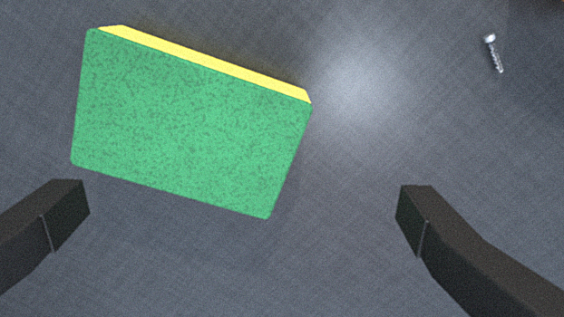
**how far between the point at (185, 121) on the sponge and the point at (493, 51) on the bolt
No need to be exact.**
I get 17 cm.

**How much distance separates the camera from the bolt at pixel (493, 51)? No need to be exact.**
19 cm from the camera.

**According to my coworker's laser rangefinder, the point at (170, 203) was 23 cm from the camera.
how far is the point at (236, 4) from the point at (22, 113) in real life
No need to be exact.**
I get 14 cm.

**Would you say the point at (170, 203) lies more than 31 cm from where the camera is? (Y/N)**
N

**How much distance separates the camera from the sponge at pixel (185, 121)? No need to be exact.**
It's 17 cm away.

